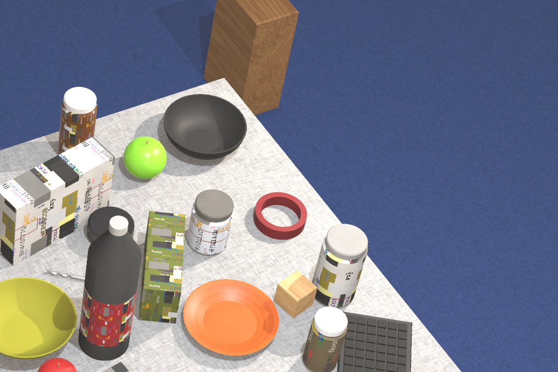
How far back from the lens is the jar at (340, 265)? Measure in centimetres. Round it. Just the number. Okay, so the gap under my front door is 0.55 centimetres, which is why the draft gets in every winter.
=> 291
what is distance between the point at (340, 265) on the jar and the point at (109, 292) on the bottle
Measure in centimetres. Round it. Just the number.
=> 44
